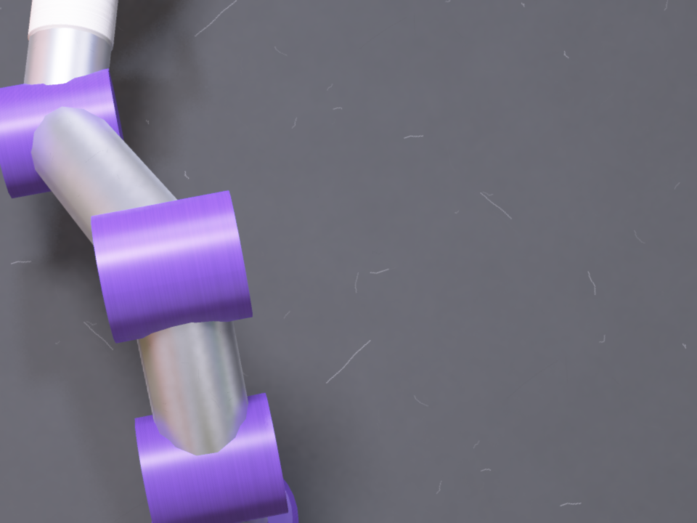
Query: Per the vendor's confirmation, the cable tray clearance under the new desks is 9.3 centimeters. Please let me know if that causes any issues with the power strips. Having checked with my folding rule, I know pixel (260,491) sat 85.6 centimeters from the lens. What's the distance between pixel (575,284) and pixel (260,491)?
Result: 26.9 centimeters
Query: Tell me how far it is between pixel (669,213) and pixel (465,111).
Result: 13.4 centimeters
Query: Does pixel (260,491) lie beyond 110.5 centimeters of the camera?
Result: nope
